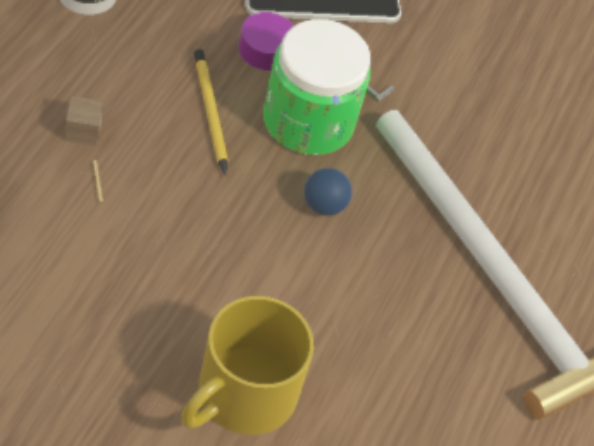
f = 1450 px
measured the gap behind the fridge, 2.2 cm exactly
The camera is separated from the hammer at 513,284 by 125.5 cm.
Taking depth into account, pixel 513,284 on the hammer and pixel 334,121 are 21.4 cm apart.
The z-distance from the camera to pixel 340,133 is 131.2 cm.
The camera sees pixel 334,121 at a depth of 129.1 cm.
